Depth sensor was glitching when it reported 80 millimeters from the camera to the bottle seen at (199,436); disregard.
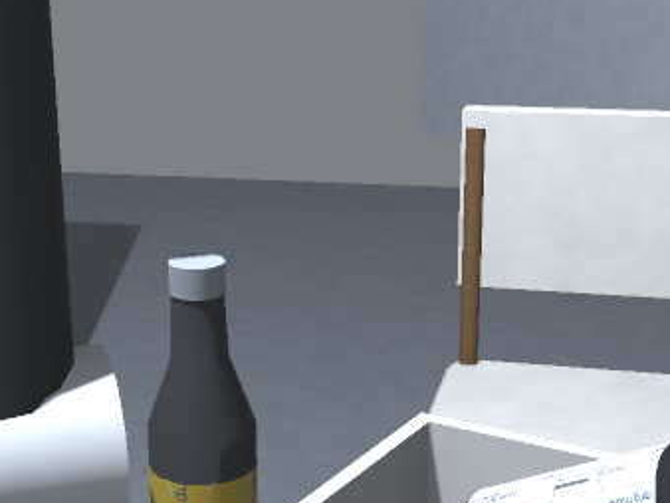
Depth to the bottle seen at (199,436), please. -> 754 millimeters.
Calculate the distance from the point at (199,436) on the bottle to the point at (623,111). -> 1411 millimeters.
